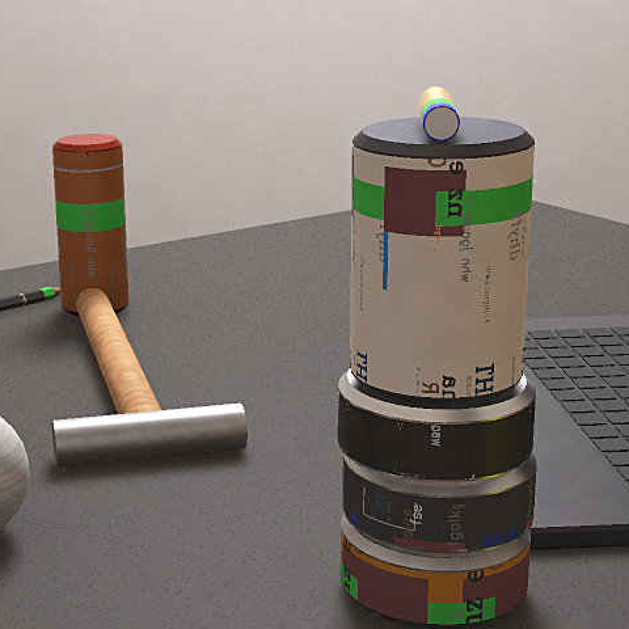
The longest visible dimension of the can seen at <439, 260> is 109mm.
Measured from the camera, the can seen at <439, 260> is 550mm away.
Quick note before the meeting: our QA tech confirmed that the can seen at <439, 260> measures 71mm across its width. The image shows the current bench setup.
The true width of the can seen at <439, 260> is 71mm.
